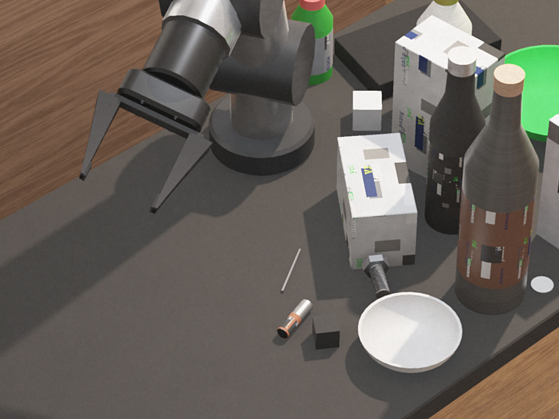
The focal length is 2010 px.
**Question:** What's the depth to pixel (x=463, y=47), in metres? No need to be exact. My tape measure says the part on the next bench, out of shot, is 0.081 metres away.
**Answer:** 2.1

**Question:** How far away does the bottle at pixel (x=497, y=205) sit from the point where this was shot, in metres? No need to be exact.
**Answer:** 2

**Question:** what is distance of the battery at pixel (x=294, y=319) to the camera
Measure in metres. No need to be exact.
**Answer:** 2.1

